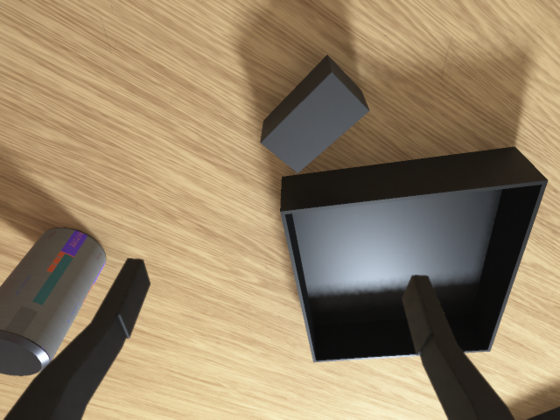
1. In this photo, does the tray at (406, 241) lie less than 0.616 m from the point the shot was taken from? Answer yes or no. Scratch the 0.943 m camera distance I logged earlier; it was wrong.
yes
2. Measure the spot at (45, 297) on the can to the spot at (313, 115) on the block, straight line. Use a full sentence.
Taking depth into account, the spot at (45, 297) on the can and the spot at (313, 115) on the block are 0.263 m apart.
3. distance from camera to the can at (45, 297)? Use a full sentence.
Measured from the camera, the can at (45, 297) is 0.302 m away.
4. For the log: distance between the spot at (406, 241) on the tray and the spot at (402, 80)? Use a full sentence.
As the crow flies, the spot at (406, 241) on the tray to the spot at (402, 80) is 0.161 m.
